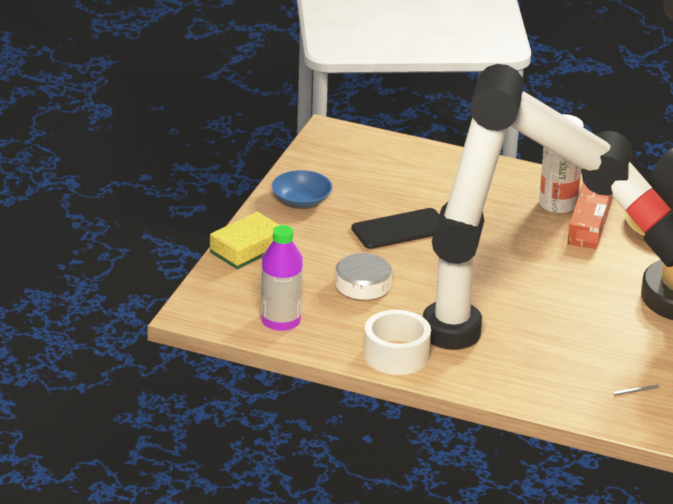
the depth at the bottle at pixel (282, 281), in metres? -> 3.85
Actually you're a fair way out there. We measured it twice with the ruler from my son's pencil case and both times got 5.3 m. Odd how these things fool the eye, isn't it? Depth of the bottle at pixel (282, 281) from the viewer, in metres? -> 5.3
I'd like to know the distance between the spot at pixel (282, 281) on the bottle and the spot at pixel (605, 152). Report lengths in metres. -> 0.69
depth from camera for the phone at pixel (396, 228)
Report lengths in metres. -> 5.68
